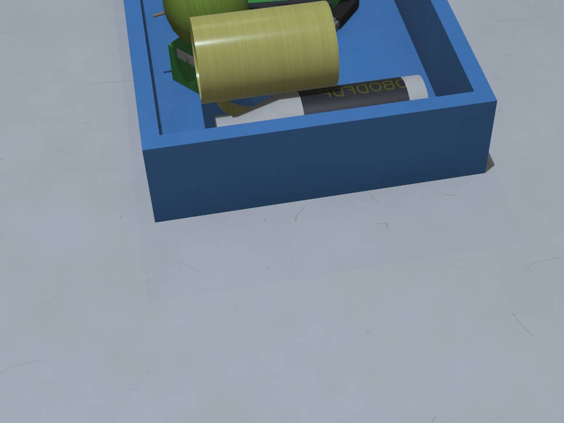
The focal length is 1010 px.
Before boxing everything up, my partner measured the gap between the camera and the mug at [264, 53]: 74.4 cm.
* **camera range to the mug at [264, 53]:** 74.4 cm
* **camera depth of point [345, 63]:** 88.3 cm
